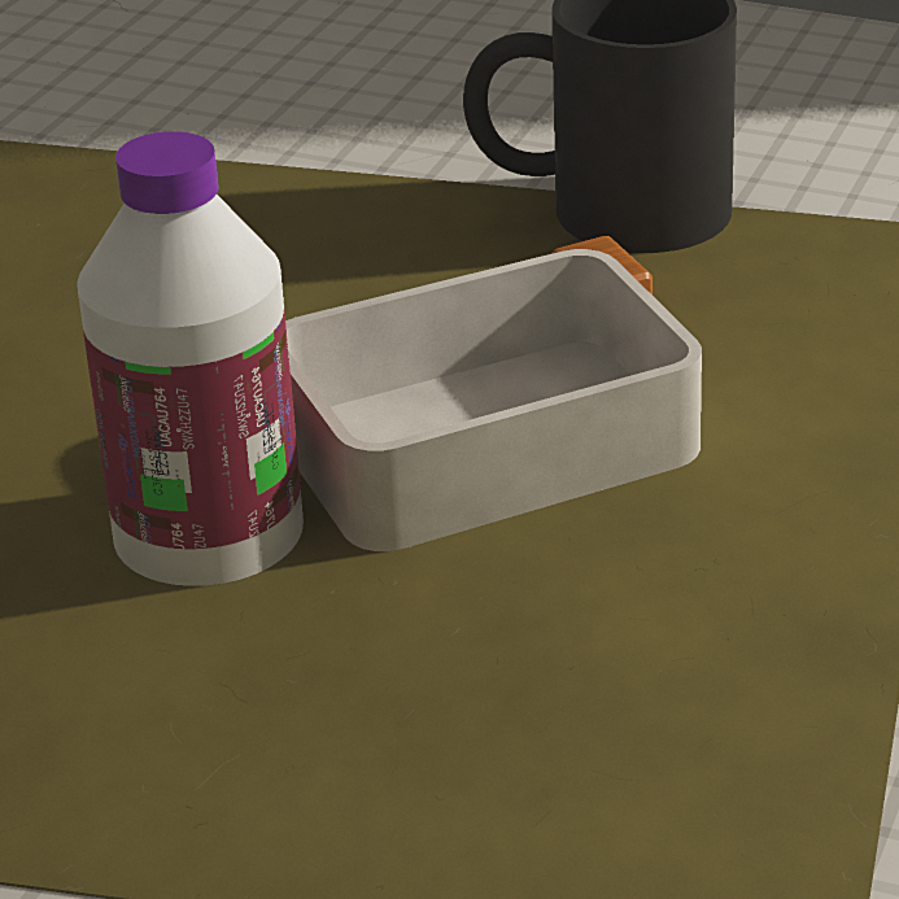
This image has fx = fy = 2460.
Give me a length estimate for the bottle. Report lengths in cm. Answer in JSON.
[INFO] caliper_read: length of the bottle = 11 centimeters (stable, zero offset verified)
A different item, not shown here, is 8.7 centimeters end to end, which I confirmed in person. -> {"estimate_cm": 11}
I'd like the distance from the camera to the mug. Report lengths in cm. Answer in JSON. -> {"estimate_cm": 70.5}
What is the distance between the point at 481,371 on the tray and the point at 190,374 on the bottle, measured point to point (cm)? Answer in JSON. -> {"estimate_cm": 12.4}
